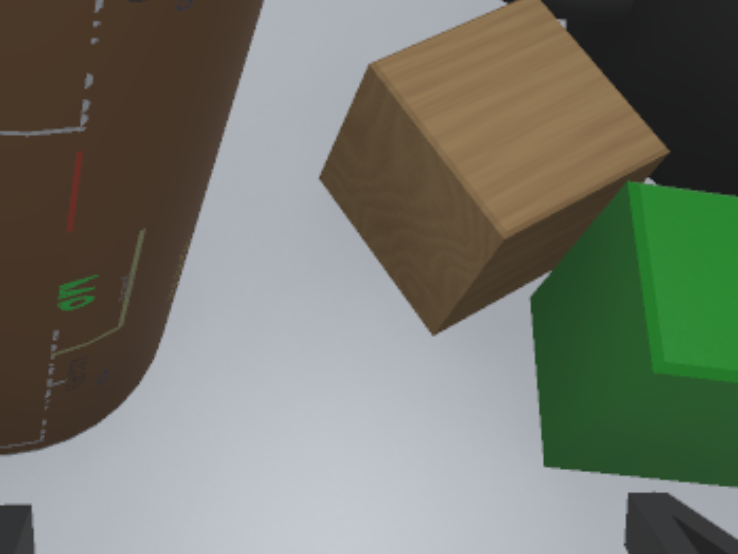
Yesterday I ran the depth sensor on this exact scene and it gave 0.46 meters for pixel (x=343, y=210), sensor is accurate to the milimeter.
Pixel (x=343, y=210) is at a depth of 0.46 meters.
